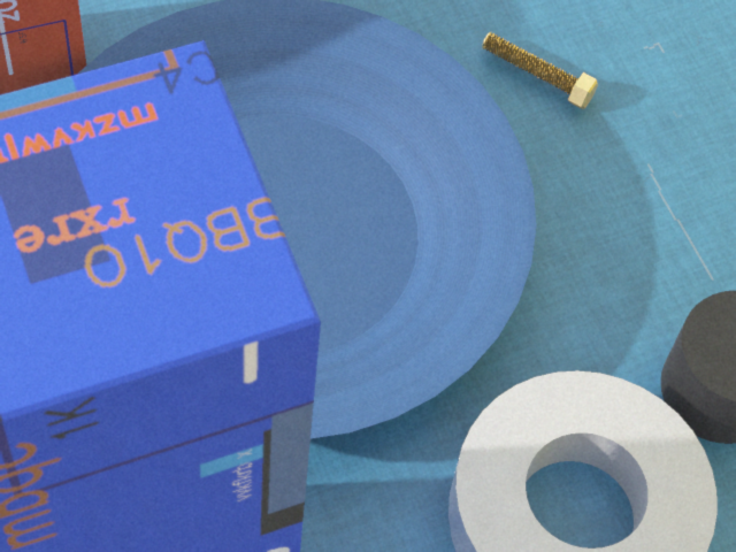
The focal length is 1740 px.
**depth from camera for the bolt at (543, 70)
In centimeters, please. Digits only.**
53

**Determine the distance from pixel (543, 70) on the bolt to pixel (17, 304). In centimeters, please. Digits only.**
29.4

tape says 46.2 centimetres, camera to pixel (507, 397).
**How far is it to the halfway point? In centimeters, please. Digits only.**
23.1

